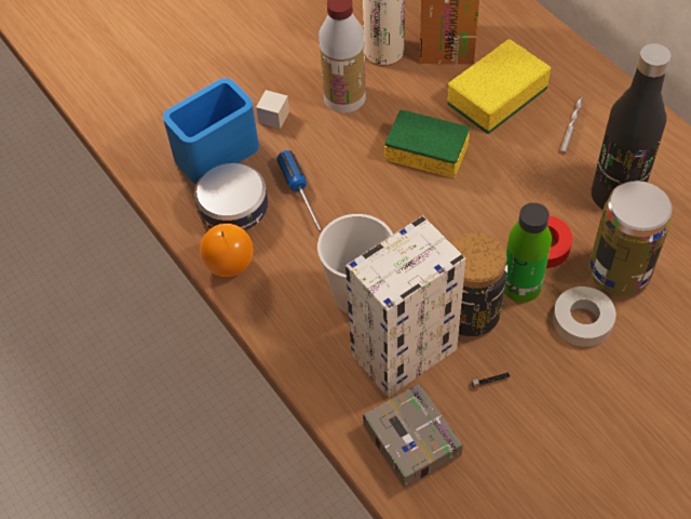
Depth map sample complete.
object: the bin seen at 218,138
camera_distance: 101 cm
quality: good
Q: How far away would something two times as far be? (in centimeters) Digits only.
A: 202
